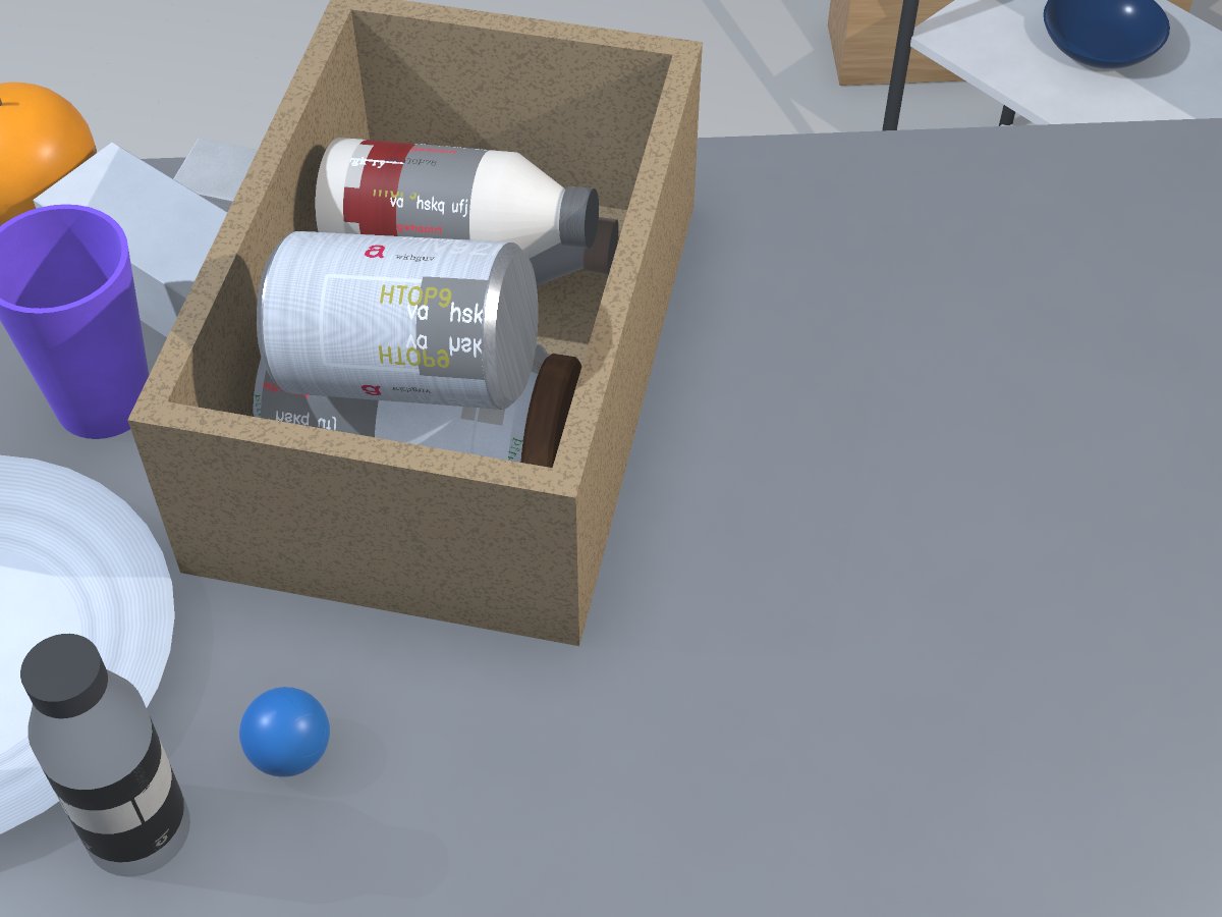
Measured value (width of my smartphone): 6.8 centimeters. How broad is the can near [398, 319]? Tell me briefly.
I'd say 7.2 centimeters.

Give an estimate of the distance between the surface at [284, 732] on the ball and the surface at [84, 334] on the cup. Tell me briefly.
They're about 22.1 centimeters apart.

